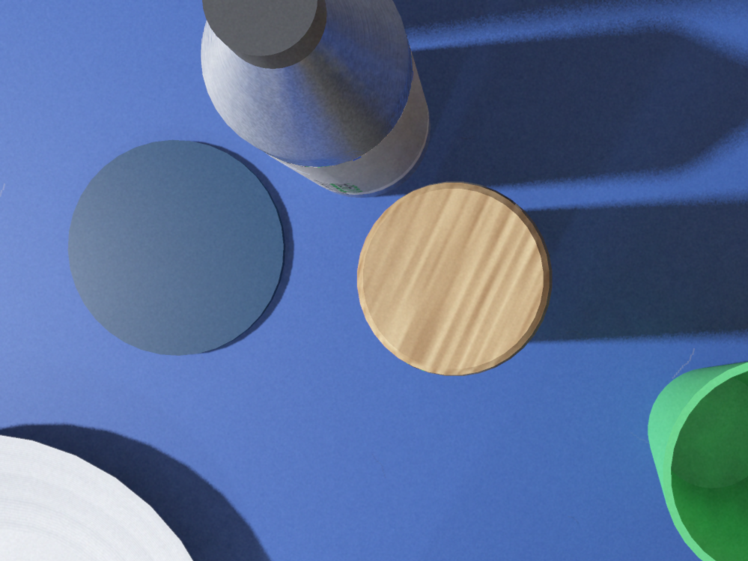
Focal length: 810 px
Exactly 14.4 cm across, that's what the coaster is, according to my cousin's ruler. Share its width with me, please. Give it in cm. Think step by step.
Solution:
Physical span = 14.4 cm (from the question)
So the width is 14.4 cm.
